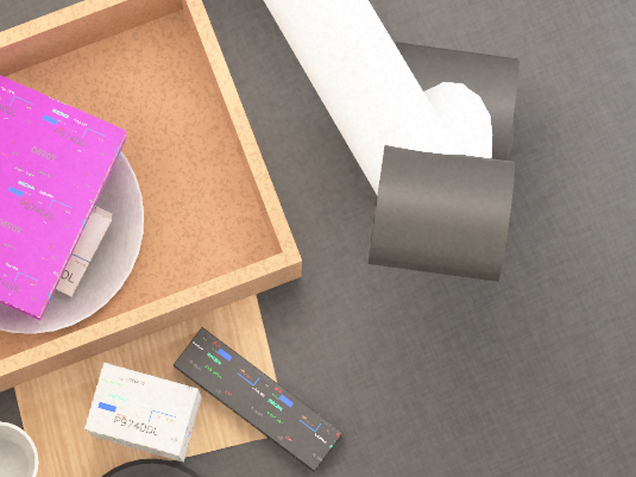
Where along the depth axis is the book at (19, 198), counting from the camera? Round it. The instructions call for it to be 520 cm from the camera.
~349 cm
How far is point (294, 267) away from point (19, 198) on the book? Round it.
~27 cm
